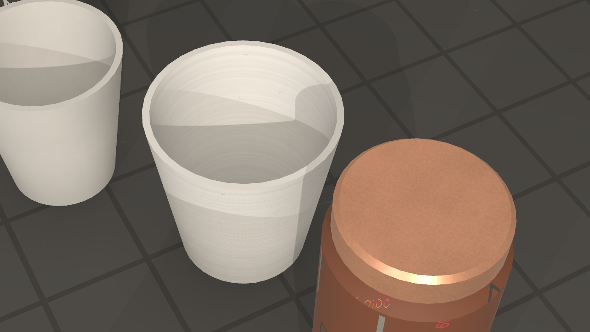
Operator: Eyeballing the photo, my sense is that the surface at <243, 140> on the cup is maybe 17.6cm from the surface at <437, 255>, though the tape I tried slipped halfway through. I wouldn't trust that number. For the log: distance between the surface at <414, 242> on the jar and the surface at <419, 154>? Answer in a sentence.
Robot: The surface at <414, 242> on the jar and the surface at <419, 154> are 3.7cm apart.
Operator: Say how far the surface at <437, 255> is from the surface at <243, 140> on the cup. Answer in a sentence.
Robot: Between the surface at <243, 140> on the cup and the surface at <437, 255>, the distance is 18.5cm.
